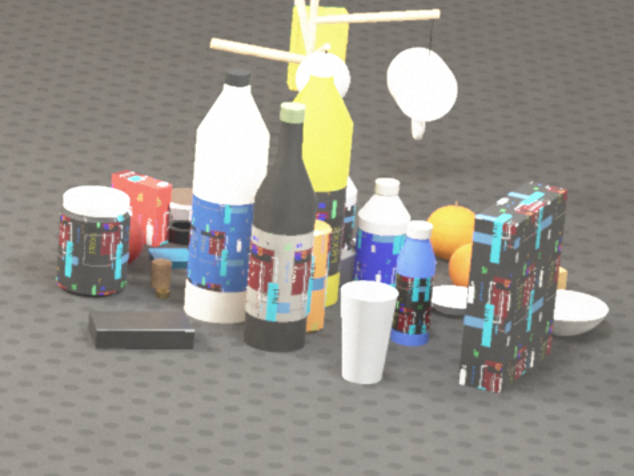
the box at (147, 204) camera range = 4.51 m
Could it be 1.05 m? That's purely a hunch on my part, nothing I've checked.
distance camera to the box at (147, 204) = 4.51 m
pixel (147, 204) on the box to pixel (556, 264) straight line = 0.6 m
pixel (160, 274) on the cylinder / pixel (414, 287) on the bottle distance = 0.35 m
